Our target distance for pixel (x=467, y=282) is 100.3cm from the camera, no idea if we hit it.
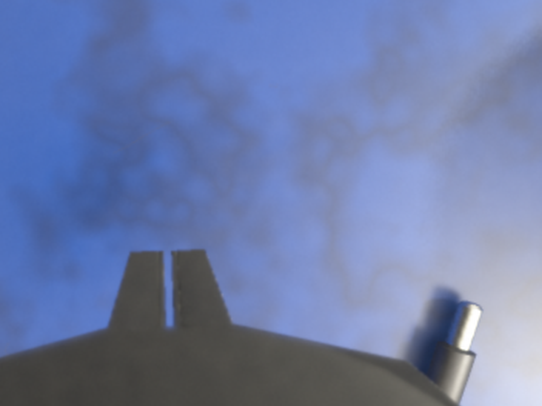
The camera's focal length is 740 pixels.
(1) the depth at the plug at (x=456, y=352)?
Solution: The plug at (x=456, y=352) has a depth from the camera of 17.3cm.
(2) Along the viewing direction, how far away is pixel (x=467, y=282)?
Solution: The z-distance from the camera to pixel (x=467, y=282) is 18cm.
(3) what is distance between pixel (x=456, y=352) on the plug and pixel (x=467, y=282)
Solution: Between pixel (x=456, y=352) on the plug and pixel (x=467, y=282), the distance is 1.7cm.
